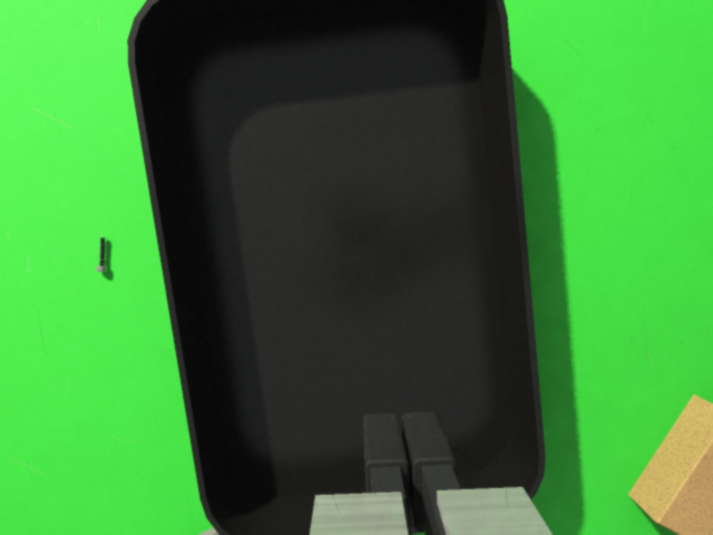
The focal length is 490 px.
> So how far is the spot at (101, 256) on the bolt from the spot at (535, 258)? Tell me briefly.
Somewhere around 251 mm.
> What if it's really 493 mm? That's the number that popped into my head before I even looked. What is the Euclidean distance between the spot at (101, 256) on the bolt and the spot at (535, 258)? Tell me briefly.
Looks like 251 mm.
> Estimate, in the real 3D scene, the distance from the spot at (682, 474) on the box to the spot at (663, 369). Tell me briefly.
roughly 58 mm
